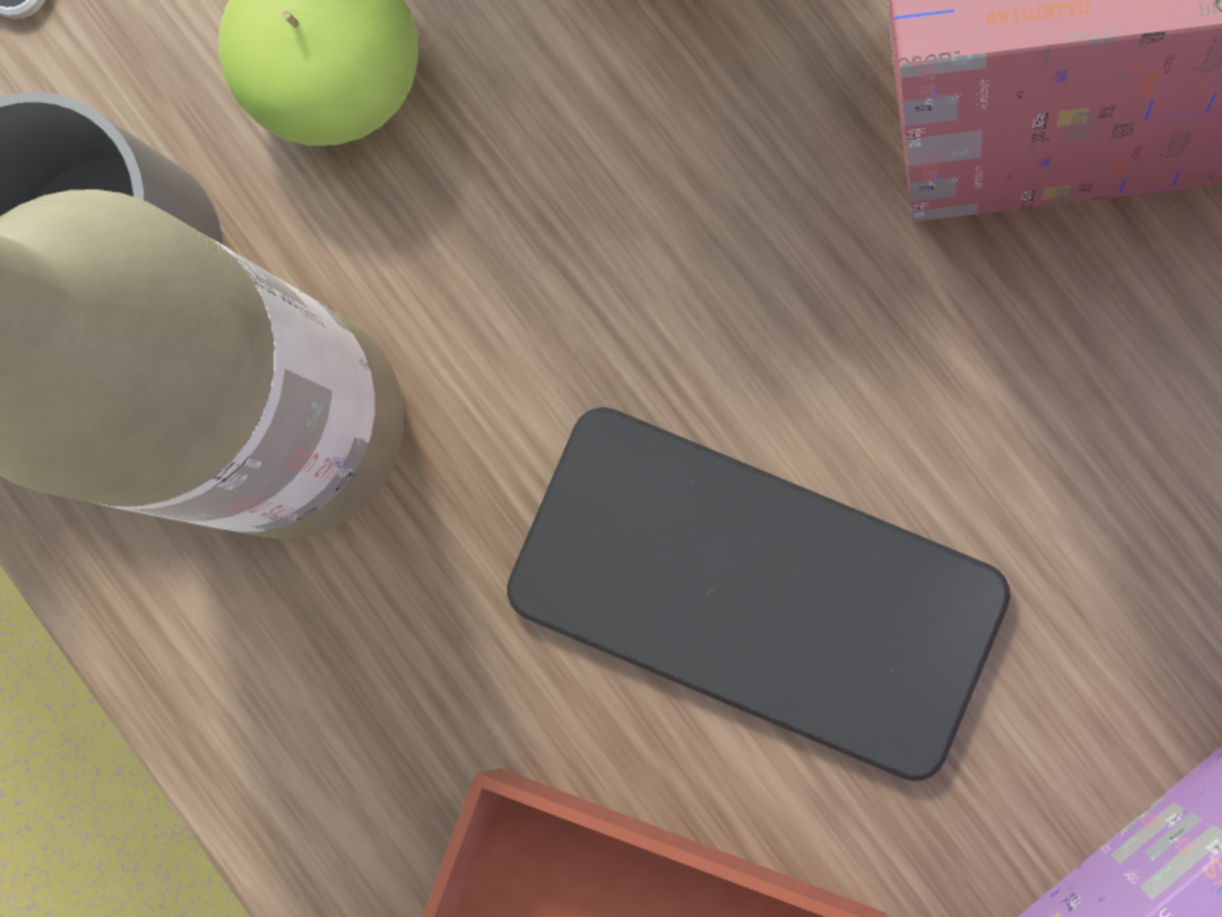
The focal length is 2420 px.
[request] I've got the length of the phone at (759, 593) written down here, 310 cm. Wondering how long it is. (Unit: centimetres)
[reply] 310 cm can't be right. It looks like about 14.8 cm.
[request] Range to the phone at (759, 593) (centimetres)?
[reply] I'd say 75.6 cm.
